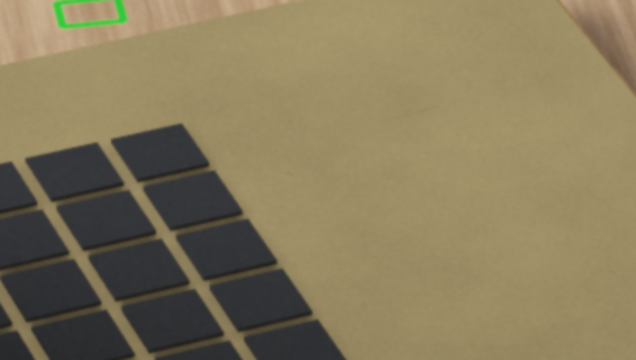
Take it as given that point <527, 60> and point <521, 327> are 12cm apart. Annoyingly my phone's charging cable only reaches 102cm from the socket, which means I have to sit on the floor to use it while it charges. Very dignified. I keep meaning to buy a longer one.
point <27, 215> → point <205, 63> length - 8cm
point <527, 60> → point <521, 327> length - 12cm
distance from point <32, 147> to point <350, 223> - 9cm
